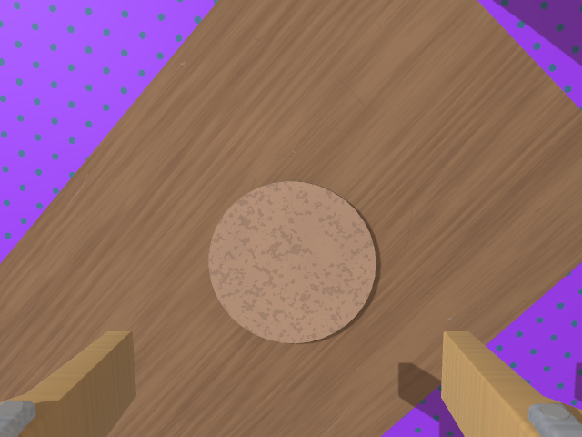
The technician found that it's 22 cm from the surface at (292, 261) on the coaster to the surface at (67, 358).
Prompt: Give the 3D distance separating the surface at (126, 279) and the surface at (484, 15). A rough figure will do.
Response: around 35 cm

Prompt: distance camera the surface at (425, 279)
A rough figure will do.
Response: around 34 cm

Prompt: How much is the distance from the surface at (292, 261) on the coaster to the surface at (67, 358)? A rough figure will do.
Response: 22 cm

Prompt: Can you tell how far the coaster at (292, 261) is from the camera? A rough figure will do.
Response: around 34 cm

